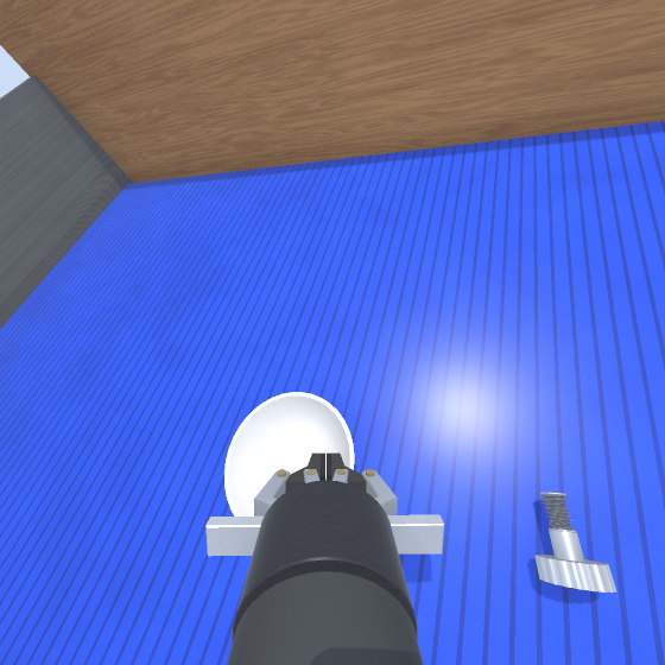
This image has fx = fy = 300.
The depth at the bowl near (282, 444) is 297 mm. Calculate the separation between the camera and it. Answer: 297 mm
